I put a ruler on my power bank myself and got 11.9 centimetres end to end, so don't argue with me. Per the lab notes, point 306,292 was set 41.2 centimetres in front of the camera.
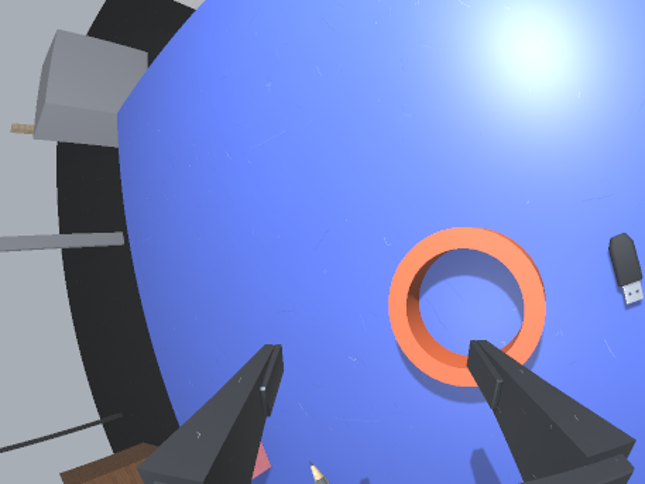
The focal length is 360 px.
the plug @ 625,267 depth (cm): 21.1
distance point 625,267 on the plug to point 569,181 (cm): 8.7
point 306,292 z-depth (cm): 41.2
